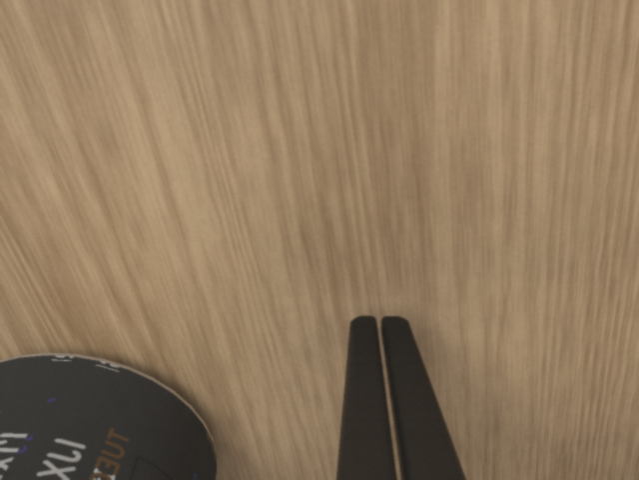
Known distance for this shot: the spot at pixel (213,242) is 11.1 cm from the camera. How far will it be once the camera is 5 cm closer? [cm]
6.1 cm
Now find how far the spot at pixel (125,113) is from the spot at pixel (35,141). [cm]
2 cm
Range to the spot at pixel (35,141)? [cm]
9.9 cm
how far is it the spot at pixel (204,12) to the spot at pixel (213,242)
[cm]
4.7 cm
